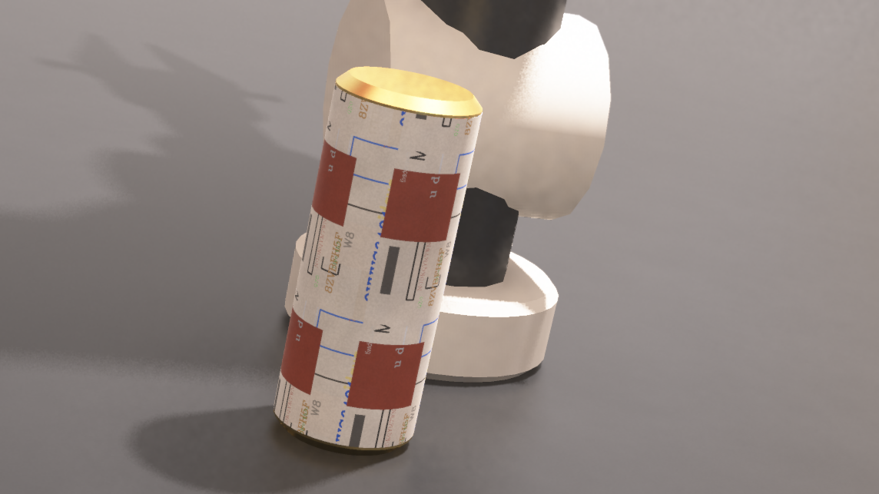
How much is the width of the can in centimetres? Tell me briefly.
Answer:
Probably around 5.2 cm.
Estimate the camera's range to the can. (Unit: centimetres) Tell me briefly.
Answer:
62.8 cm.
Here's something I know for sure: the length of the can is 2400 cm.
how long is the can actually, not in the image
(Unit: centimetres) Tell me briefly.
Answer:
Roughly 13.9 cm. The 2400 cm figure must have the wrong number or unit.
